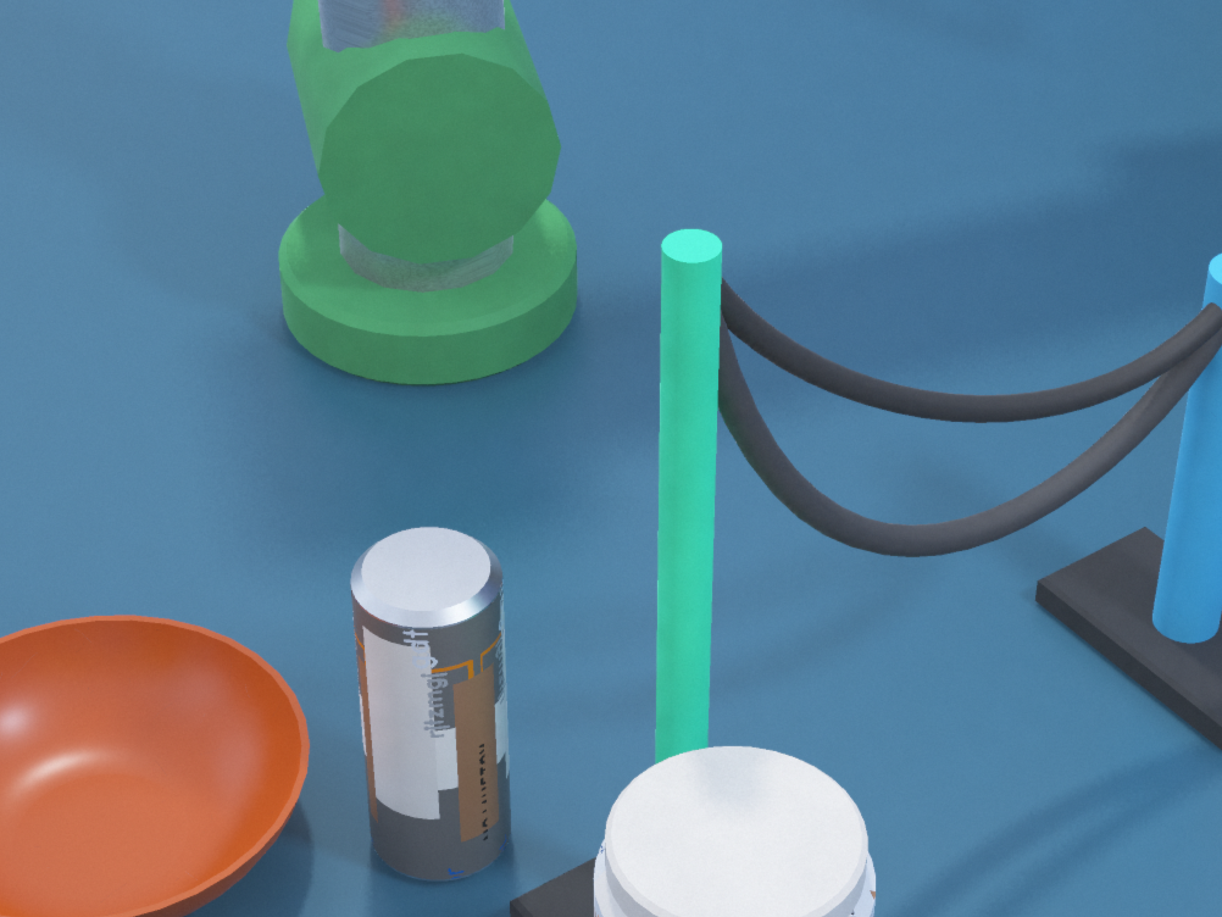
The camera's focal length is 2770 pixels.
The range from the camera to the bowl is 42 inches.
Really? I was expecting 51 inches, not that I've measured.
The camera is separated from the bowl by 42 inches.
